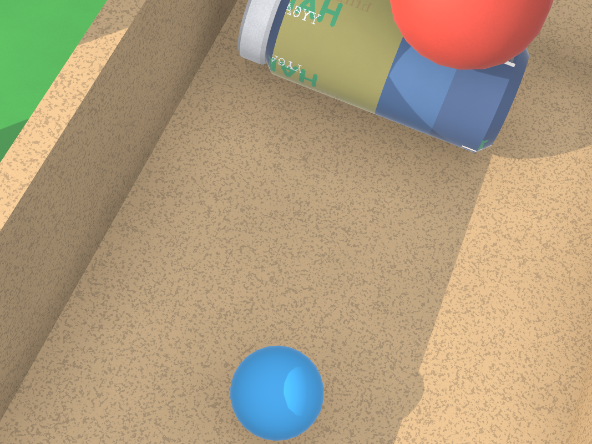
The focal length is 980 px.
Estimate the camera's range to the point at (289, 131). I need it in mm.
505 mm.
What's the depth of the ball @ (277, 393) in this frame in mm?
396 mm.
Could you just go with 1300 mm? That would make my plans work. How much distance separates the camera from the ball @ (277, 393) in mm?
396 mm.
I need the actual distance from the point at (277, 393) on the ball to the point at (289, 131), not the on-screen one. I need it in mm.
159 mm.
